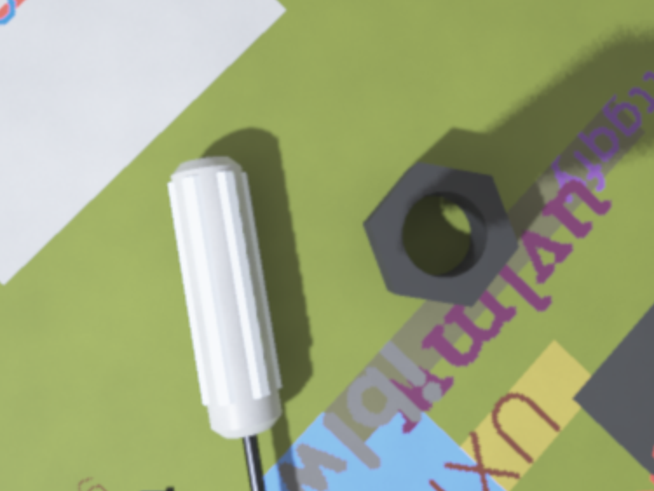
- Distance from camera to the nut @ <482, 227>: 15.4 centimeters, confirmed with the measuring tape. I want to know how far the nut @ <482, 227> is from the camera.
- 15.4 centimeters
